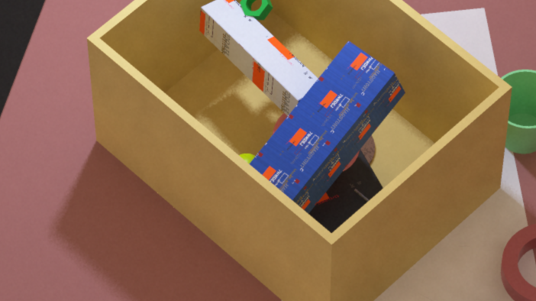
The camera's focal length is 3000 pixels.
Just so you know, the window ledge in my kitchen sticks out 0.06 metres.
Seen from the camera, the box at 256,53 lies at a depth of 3.56 metres.
